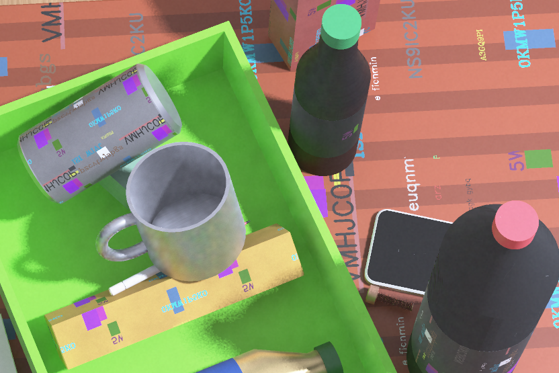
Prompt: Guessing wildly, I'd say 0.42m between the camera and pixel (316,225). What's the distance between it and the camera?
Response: 1.62m

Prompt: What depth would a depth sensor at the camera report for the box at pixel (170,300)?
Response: 1.62m

